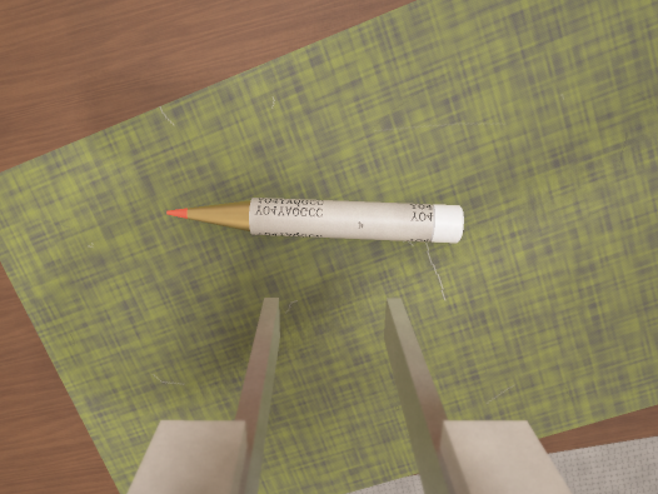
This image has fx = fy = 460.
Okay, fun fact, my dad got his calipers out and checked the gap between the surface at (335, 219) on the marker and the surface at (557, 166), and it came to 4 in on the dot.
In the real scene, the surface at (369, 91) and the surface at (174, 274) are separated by 5 in, point to point.
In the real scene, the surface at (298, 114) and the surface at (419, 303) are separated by 4 in, point to point.
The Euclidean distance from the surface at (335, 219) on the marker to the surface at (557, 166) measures 4 in.
